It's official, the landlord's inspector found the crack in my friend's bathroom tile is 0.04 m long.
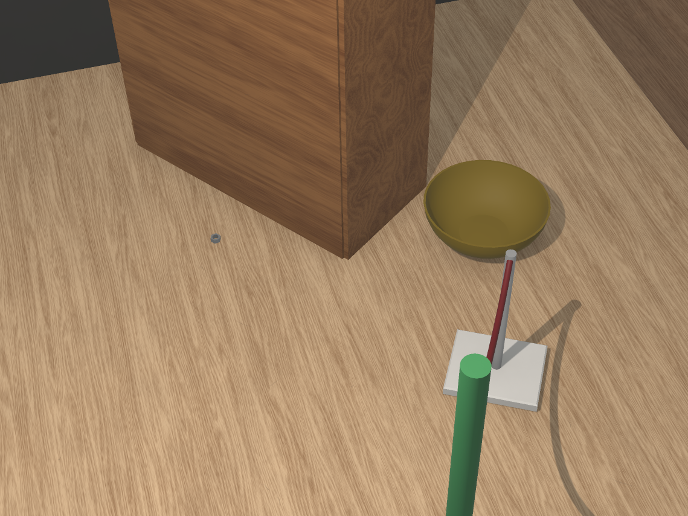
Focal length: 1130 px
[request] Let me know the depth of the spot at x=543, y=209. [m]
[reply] 1.59 m
